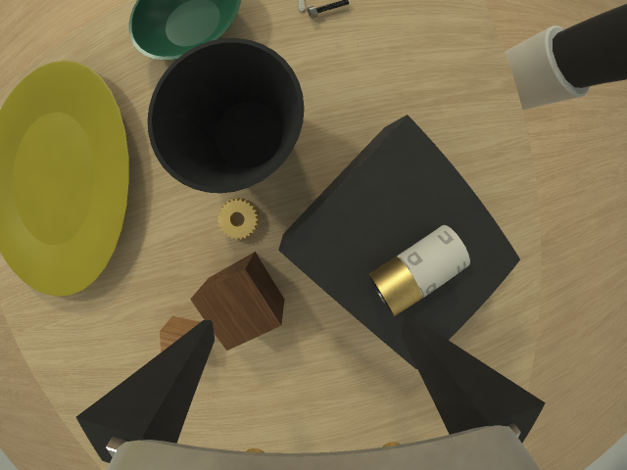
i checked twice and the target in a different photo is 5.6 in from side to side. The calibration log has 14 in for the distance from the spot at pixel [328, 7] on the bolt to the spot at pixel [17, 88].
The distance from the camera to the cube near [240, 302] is 8 in.
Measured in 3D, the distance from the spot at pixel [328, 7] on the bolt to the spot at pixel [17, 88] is 14 in.
